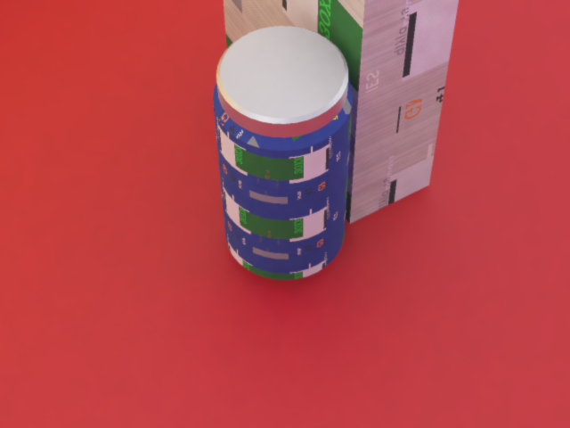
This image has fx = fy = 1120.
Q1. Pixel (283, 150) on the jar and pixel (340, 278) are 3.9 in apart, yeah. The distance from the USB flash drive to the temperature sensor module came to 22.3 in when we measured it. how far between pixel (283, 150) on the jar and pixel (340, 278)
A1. 3.9 in

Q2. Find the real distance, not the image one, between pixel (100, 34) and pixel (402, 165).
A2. 7.4 in

